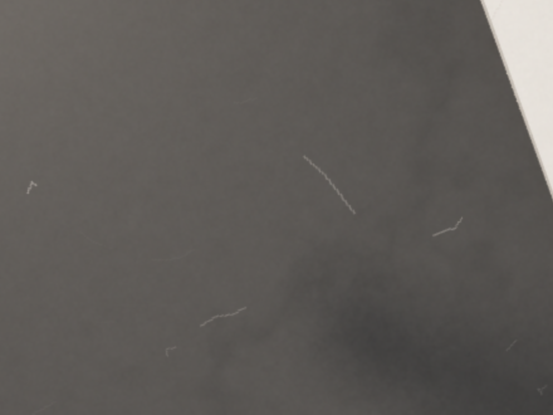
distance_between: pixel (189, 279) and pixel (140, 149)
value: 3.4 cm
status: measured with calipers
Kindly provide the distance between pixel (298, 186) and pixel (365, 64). Around 3 cm.
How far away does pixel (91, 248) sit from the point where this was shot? Around 16 cm.
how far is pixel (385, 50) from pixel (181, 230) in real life Around 6 cm.
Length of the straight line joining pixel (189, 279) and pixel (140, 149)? 3.4 cm.
